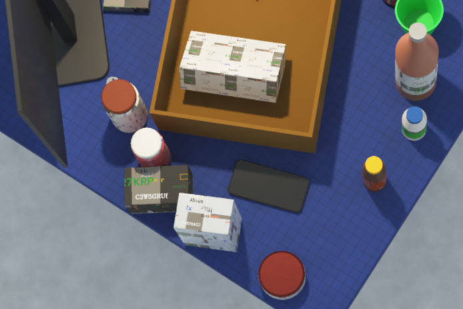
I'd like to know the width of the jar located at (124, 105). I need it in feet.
0.2
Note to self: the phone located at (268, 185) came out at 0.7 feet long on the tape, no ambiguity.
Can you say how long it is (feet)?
0.7
